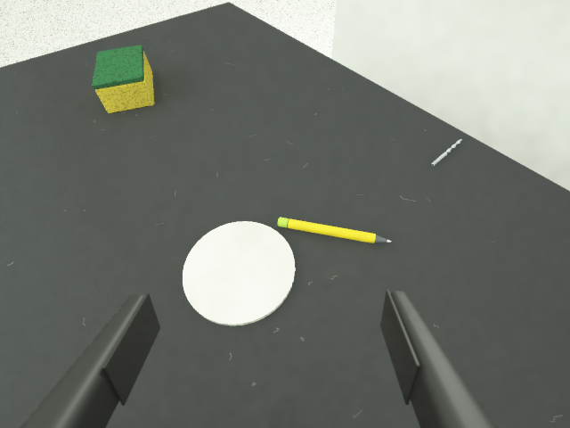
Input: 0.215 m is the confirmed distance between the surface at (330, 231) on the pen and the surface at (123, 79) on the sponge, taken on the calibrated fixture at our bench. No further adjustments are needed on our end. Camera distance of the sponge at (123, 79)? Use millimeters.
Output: 248 millimeters from the camera.
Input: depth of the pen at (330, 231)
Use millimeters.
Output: 178 millimeters.
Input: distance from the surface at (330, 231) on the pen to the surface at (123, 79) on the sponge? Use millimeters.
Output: It comes to 215 millimeters.
